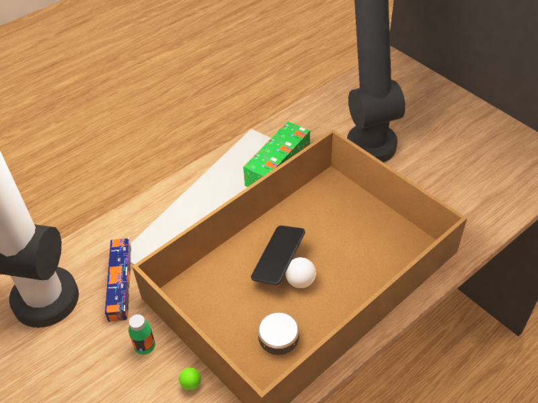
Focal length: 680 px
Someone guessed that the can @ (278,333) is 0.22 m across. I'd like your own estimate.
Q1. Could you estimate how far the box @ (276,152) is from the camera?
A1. Around 1.69 m.

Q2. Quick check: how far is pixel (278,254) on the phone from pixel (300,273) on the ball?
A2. About 0.07 m apart.

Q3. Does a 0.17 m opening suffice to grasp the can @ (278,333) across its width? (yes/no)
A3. yes

